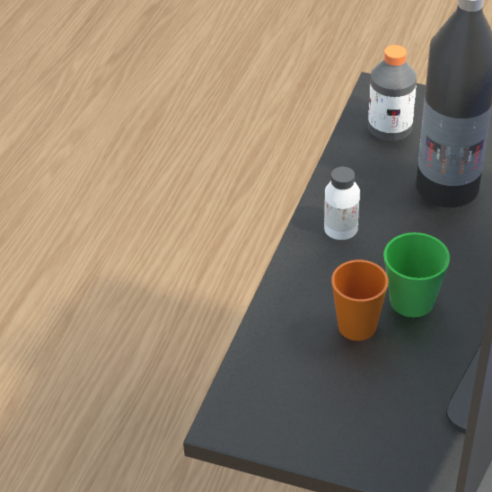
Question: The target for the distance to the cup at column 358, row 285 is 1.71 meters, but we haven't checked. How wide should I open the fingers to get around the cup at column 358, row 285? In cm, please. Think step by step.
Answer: Distance from the camera ≈ 136.3 cm
Endpoints: (333, 293), (382, 306)
Size in pixels = √((382 - 333)² + (306 - 293)²) = 51 px
Focal length ≈ 1160 px
True size = distance from the camera × size in pixels / focal length = 136.3 × 51 / 1160 = 6.0 cm
